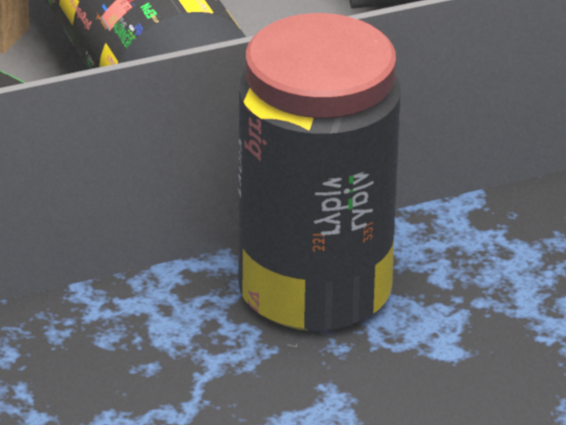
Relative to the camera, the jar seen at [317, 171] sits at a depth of 134 centimetres.
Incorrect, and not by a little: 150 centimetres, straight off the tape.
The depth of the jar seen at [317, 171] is 150 centimetres.
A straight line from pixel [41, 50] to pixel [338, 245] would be 33 centimetres long.
